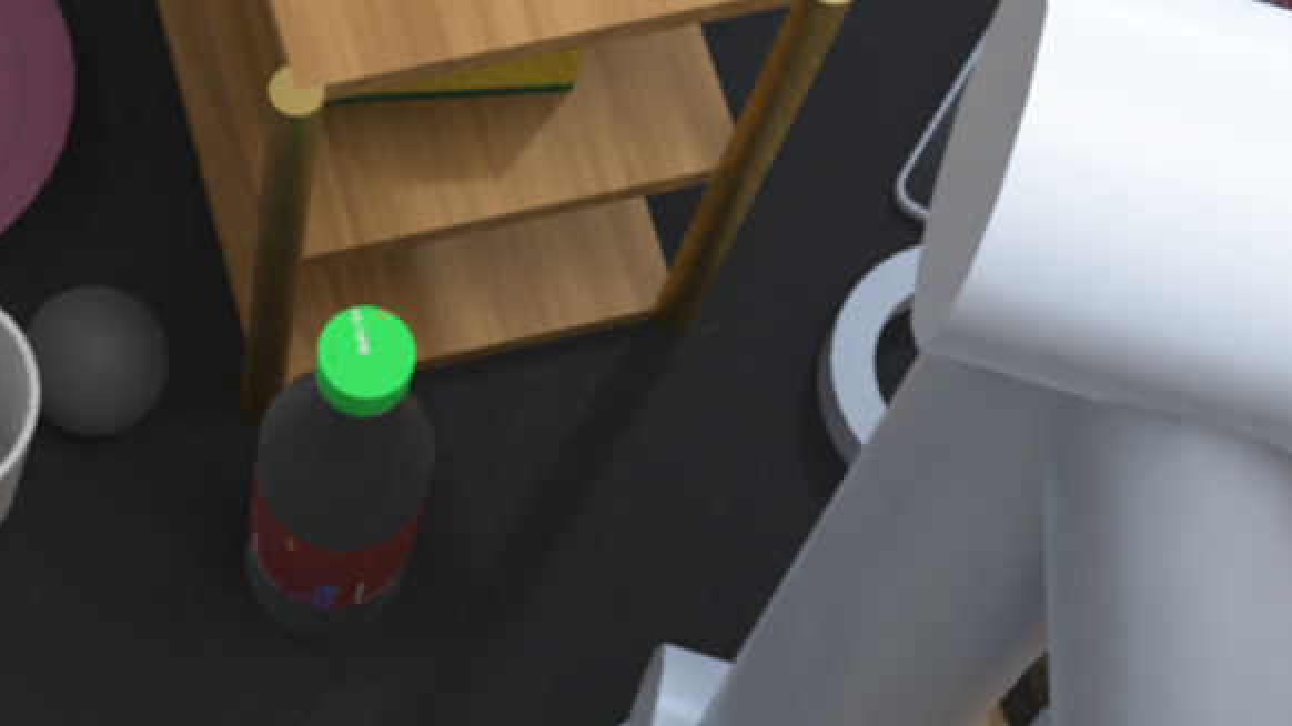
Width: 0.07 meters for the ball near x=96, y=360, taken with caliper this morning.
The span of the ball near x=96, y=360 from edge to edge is 0.07 meters.
